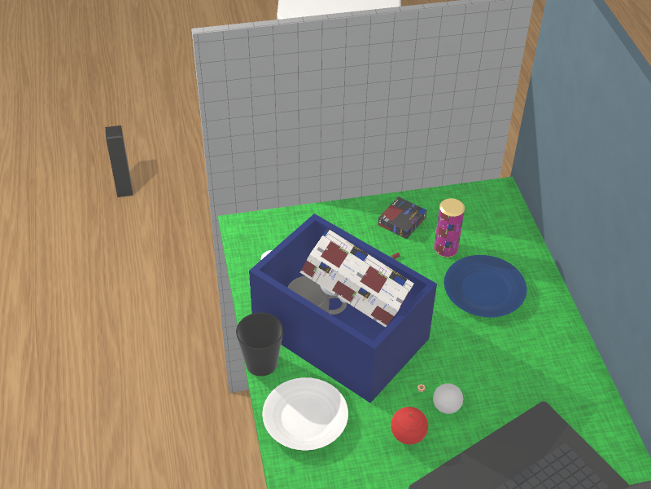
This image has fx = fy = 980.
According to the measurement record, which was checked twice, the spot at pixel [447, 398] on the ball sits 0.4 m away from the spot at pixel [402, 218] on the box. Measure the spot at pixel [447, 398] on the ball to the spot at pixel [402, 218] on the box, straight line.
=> 0.4 m, going by the figure you gave.
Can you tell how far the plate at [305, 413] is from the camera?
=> That's 1.5 m.
